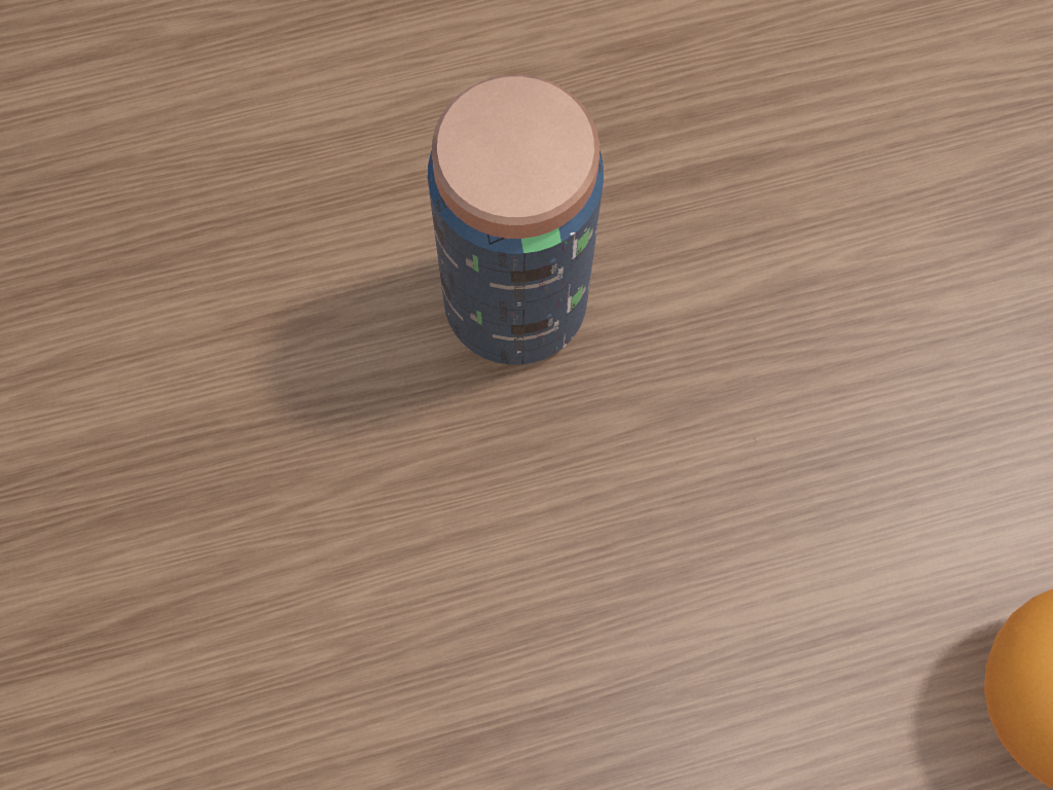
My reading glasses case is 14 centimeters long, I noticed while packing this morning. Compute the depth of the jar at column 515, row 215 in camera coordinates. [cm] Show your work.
True size ~ 5.9 cm
Edge pixels: (433, 220), (597, 220)
Size in the image = 597 - 433 = 164 px
Focal length ~ 1380 px
Distance = focal length * true size / size in the image = 1380 * 5.9 / 164 = 49.6 cm
